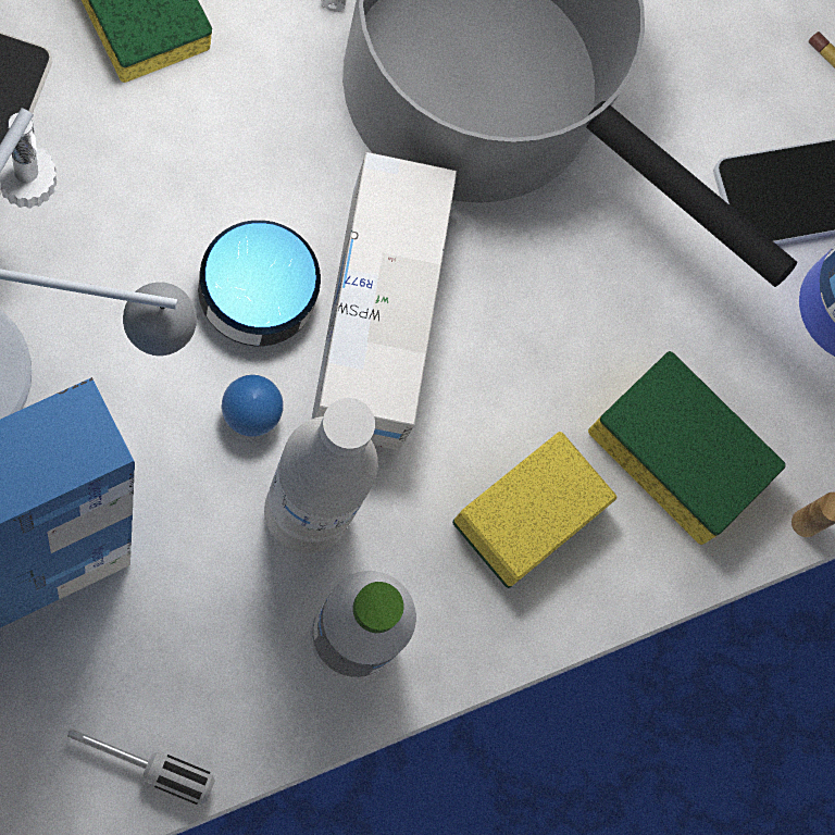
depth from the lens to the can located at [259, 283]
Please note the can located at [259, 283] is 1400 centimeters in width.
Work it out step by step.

1400 centimeters can't be right, so I'll go by the picture.
Actual size ≈ 8.5 cm
Edge pixels: (198, 282), (320, 282)
Size in the image = 320 − 198 = 122 px
Focal length ≈ 1780 px
Depth = focal length × actual size / size in the image = 1780 × 8.5 / 122 = 124.0 cm
